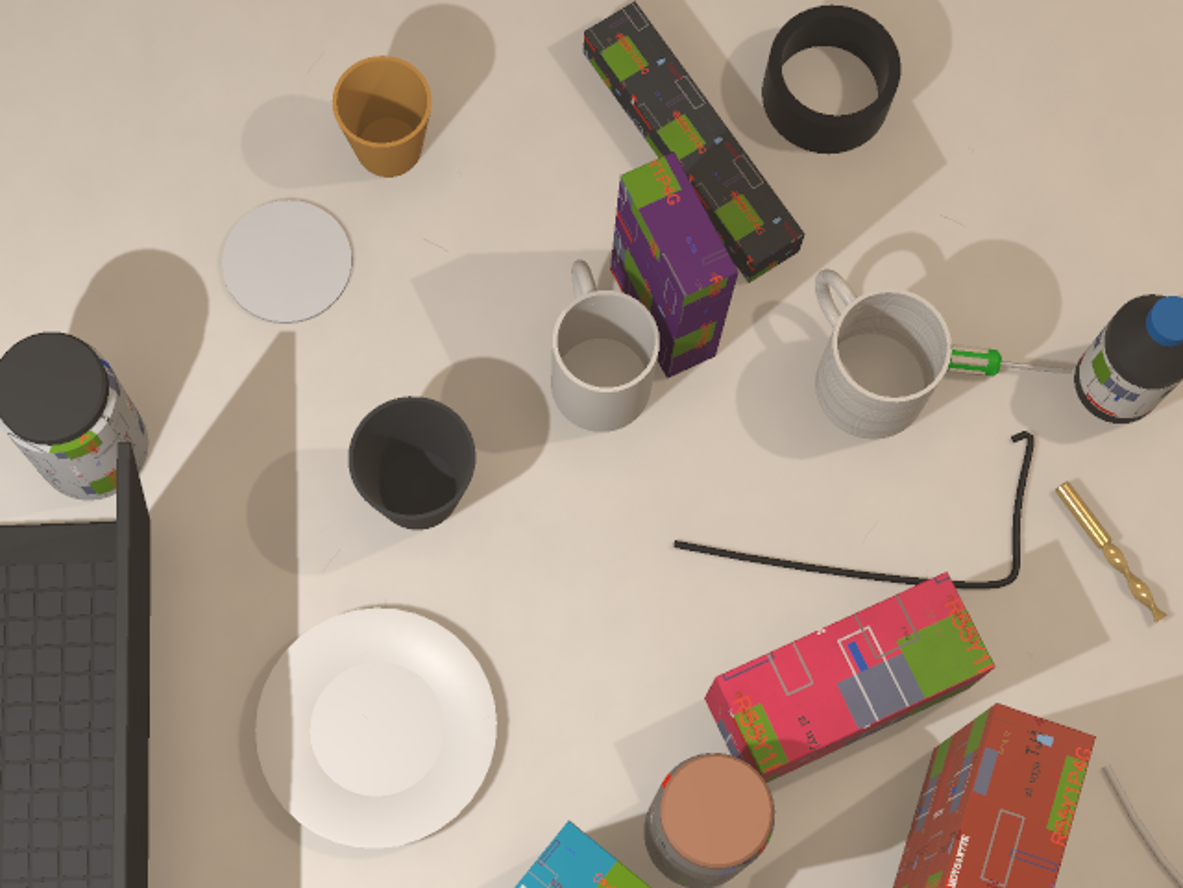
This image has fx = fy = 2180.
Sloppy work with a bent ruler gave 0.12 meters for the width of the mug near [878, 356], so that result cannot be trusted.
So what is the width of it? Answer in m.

My estimate is 0.09 meters.

